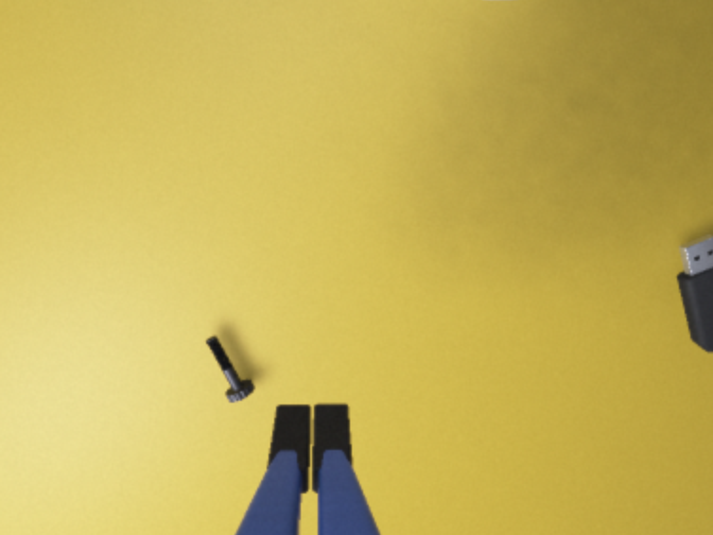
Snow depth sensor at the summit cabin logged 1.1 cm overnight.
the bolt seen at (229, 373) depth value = 21.5 cm
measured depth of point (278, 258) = 21.3 cm
